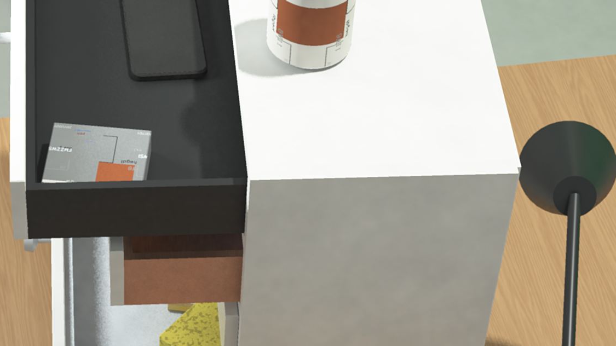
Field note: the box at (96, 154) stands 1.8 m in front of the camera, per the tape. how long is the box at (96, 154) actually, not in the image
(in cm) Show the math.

Distance from the camera: about 180.0 cm (your figure)
Opposite edges: (47, 152), (149, 161)
Size in pixels = sqrt((149 - 47)^2 + (161 - 152)^2) = 102 px
Focal length: about 1940 px
Real size = distance from the camera * size in pixels / focal length = 180.0 * 102 / 1940 = 9.5 cm
